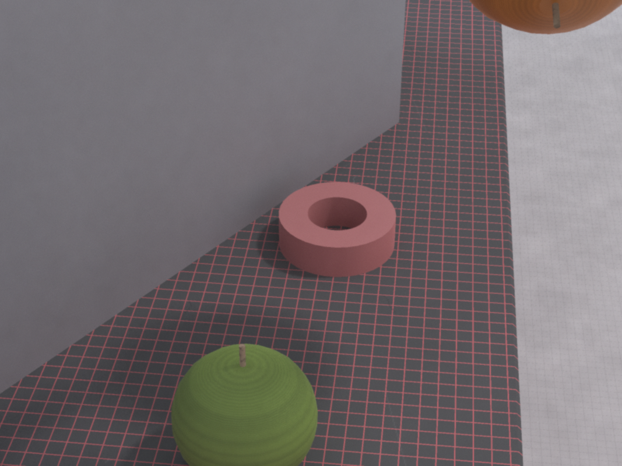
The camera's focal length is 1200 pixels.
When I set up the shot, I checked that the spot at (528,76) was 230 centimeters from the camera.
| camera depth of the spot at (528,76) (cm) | 230 |
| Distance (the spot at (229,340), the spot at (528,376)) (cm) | 105.7 |
